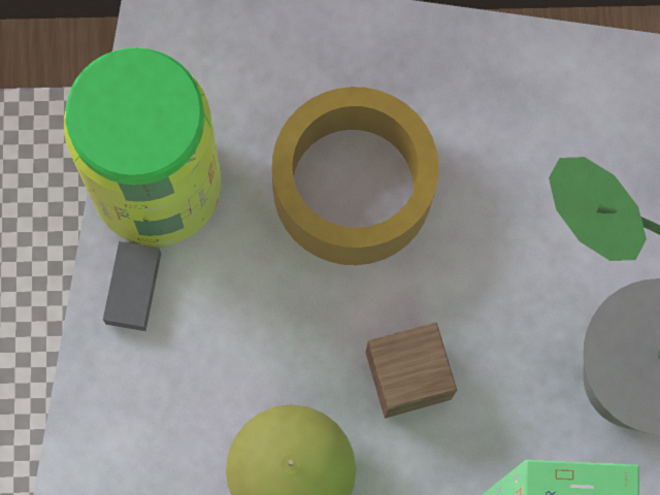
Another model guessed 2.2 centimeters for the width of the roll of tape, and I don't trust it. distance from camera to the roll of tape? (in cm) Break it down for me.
Actual size ≈ 9.9 cm
Opposite edges: (272, 175), (437, 175)
Size in the image = 437 - 272 = 165 px
Focal length ≈ 1660 px
Distance from the camera = focal length * actual size / size in the image = 1660 * 9.9 / 165 = 99.6 cm
